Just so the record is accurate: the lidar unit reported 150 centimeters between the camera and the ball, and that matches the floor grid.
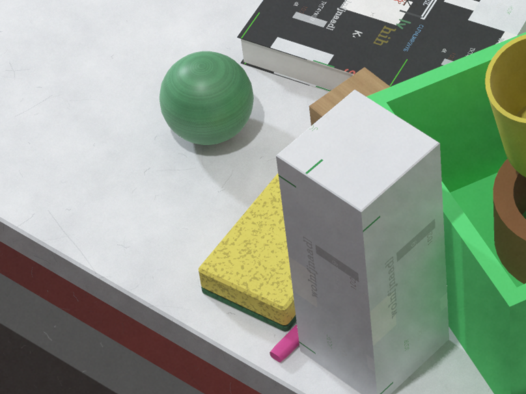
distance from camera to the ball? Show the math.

Distance from the camera ≈ 150.0 cm (your figure)
No estimate is needed, so the answer is 150.0 cm.
